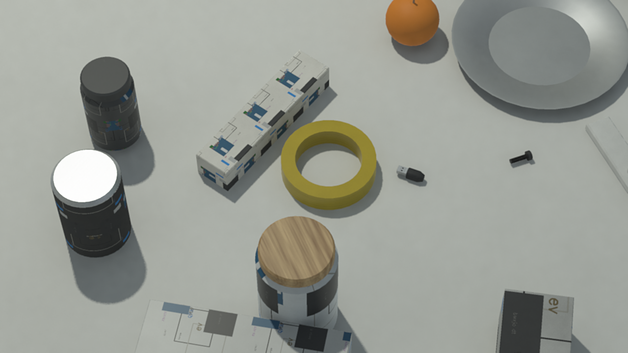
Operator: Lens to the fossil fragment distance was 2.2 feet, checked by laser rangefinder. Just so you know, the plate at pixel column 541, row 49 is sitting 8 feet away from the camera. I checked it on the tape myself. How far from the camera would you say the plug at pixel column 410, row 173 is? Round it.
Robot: roughly 8 feet
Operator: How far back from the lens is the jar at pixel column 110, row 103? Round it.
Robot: roughly 7 feet
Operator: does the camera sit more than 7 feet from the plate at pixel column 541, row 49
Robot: yes
